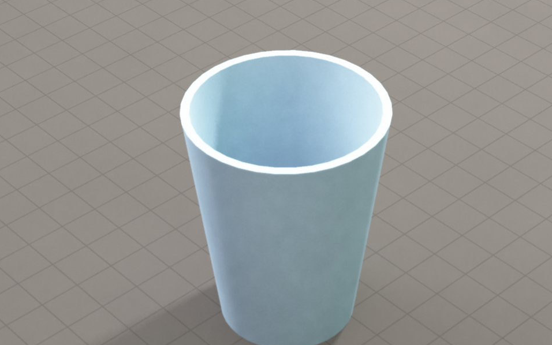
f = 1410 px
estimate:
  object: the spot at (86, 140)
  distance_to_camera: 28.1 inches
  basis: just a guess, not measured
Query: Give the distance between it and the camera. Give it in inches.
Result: 24.8 inches
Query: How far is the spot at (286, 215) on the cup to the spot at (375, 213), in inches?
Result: 4.7 inches
